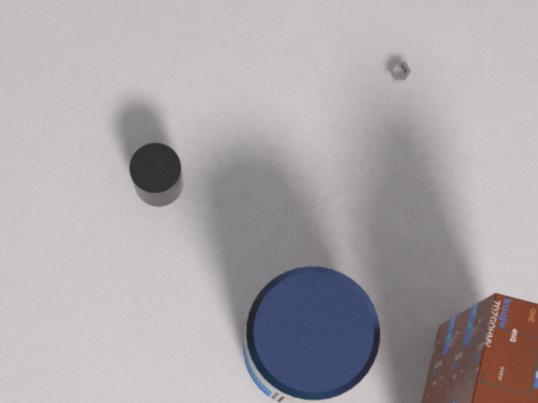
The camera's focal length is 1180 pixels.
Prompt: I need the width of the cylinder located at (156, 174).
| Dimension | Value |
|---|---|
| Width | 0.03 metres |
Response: No need to estimate: it's 0.03 metres.

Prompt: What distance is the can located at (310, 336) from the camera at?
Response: 0.621 metres from the camera.

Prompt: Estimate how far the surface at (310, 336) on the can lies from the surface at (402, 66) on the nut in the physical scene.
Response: Straight line: 0.222 metres.

